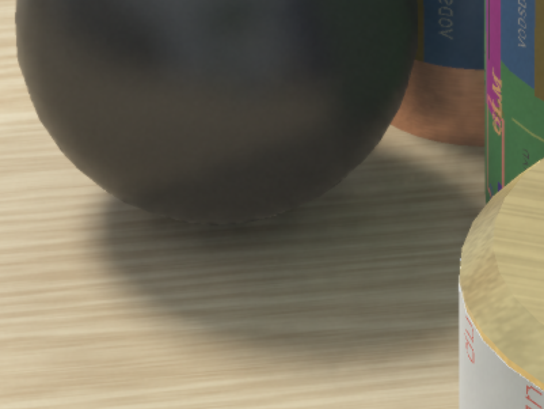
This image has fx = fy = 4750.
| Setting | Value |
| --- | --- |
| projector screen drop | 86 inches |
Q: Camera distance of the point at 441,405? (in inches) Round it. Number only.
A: 29
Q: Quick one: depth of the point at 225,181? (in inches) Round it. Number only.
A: 30
